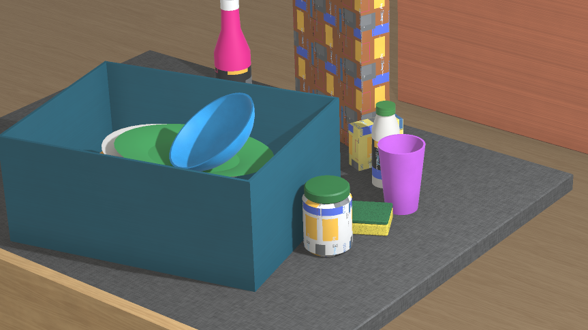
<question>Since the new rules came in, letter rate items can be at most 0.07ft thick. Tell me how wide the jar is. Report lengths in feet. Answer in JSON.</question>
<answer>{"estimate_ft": 0.2}</answer>
